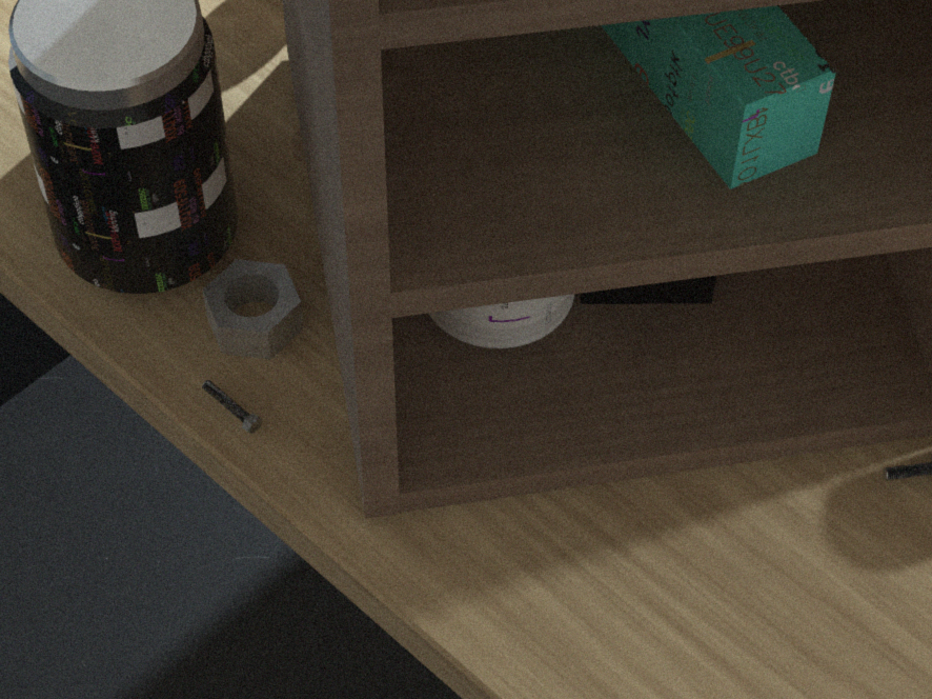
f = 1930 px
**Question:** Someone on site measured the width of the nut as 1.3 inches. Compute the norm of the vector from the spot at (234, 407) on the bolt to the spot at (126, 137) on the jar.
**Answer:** 4.1 inches

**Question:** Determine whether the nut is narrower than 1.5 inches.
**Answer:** Yes

